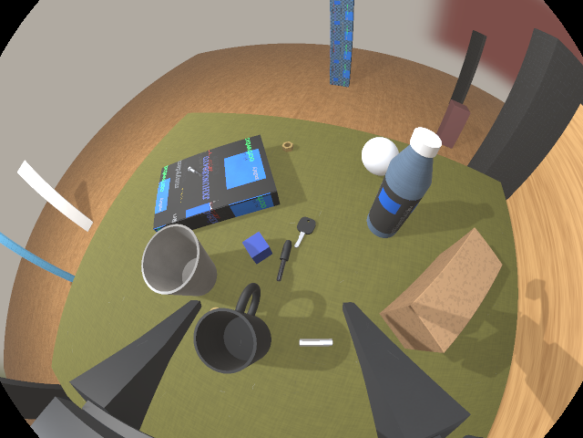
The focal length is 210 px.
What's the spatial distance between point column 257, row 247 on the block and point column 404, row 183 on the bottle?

7.5 in

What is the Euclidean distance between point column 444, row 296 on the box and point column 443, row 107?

111.1 in

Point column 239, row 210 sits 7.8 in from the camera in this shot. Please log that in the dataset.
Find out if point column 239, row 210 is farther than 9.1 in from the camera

no

